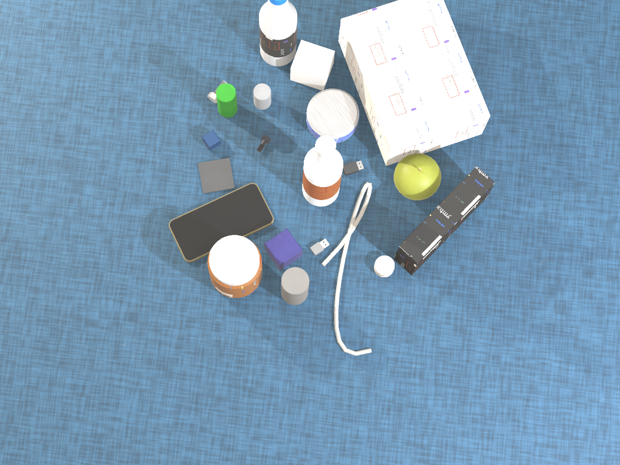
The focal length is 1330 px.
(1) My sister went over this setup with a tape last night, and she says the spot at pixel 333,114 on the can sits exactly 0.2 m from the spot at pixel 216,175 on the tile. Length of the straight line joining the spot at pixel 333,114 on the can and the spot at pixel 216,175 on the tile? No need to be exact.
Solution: 0.2 m
